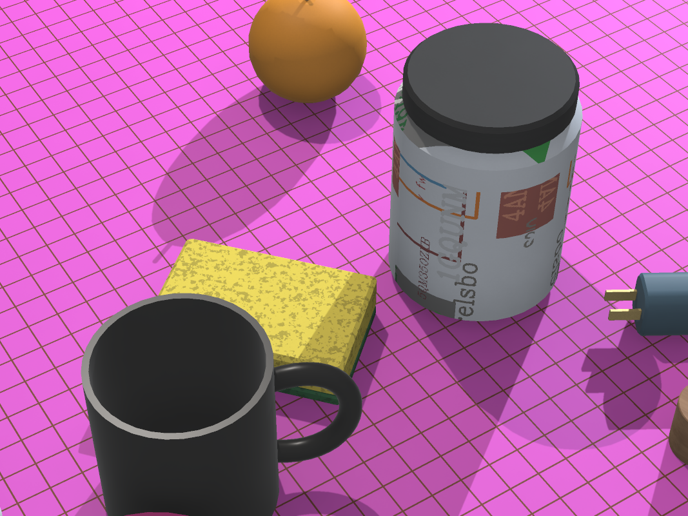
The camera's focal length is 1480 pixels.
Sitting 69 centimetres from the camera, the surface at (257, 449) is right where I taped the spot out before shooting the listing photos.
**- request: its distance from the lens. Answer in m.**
0.69m.

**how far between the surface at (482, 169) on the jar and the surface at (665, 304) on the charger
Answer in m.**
Roughly 0.139m.

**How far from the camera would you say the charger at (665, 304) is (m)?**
Roughly 0.807m.

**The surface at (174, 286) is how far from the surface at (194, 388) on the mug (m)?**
Roughly 0.076m.

